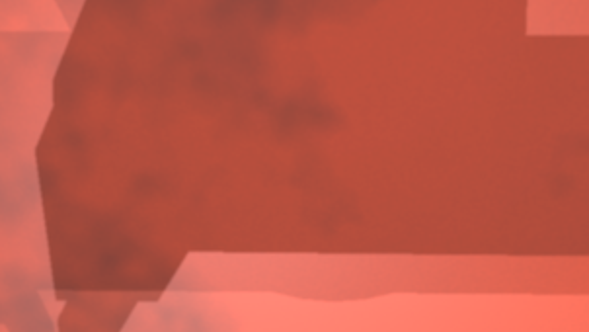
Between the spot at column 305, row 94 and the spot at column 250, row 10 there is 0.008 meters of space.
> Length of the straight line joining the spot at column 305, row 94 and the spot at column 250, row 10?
0.008 meters
